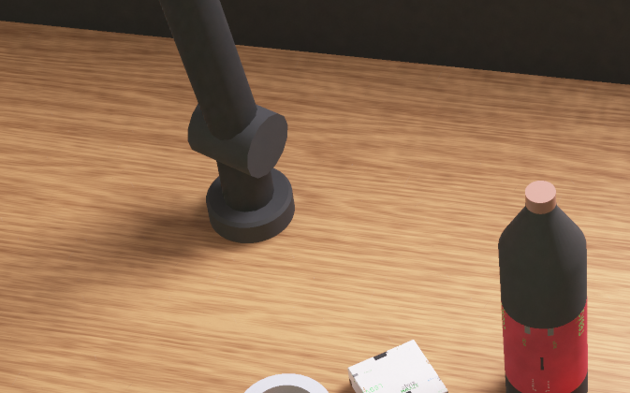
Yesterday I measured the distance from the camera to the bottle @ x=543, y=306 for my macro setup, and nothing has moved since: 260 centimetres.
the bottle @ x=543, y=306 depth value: 260 centimetres
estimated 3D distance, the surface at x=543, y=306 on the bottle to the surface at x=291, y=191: 57 centimetres
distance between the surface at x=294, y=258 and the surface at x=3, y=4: 75 centimetres
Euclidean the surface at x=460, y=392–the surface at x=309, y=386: 20 centimetres
